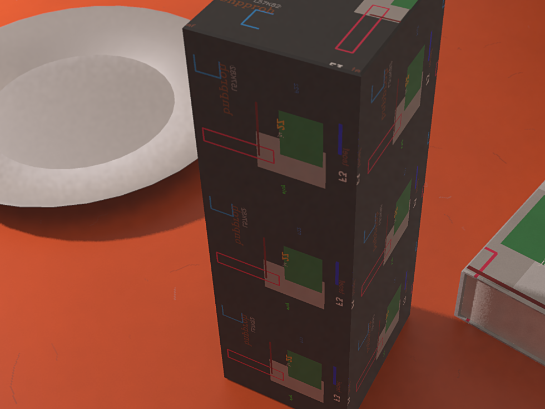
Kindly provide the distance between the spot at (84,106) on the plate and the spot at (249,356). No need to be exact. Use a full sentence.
The direct distance between the spot at (84,106) on the plate and the spot at (249,356) works out to 26 centimeters.
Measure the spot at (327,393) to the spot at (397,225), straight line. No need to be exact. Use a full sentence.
The 3D distance between the spot at (327,393) and the spot at (397,225) comes to 8 centimeters.
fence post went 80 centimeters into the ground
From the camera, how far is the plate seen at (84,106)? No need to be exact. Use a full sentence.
The plate seen at (84,106) is at a depth of 59 centimeters.
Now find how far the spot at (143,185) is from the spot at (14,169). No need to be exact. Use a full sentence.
In the real scene, the spot at (14,169) and the spot at (143,185) are separated by 9 centimeters, point to point.
